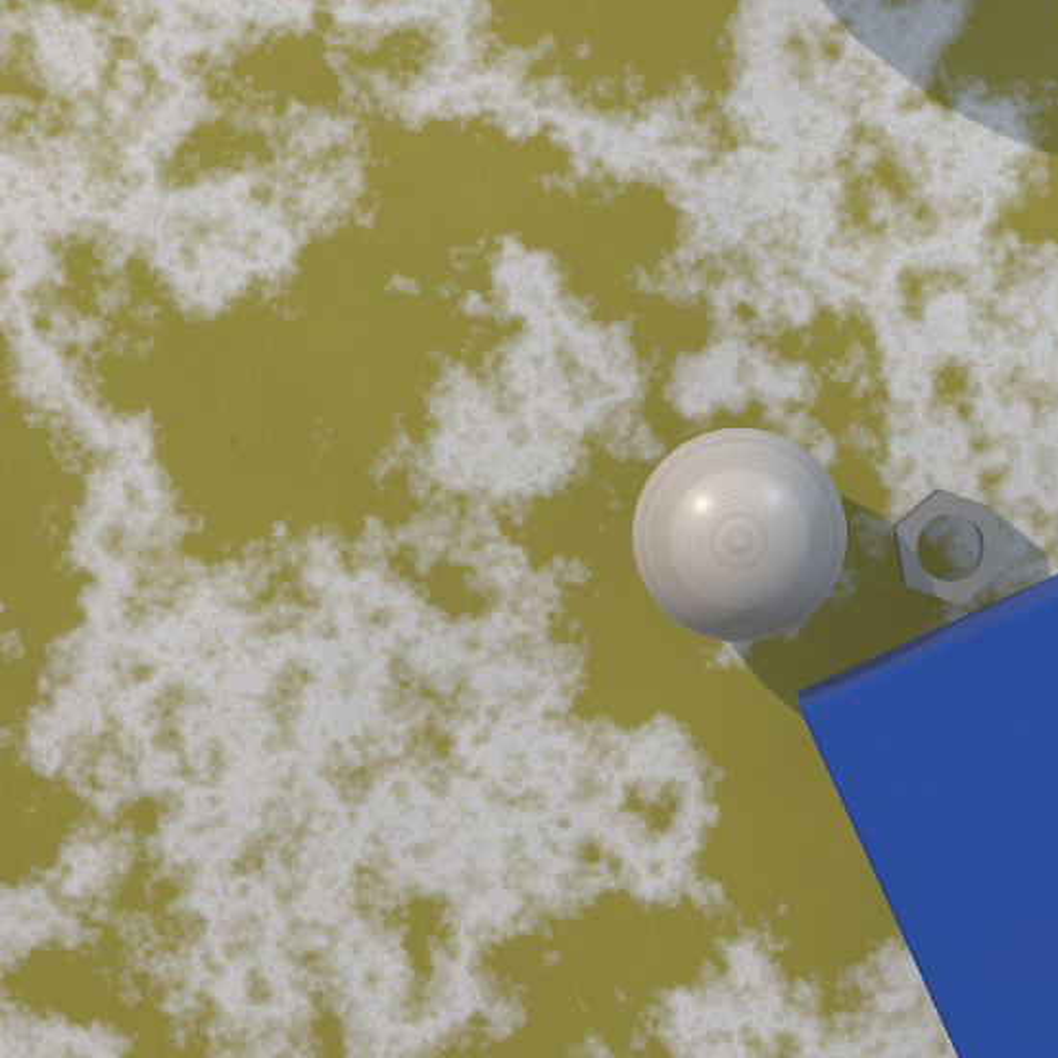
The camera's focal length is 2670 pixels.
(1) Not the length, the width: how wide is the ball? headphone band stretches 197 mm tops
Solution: Roughly 38 mm.
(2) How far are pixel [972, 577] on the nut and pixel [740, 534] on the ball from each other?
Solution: It comes to 54 mm.
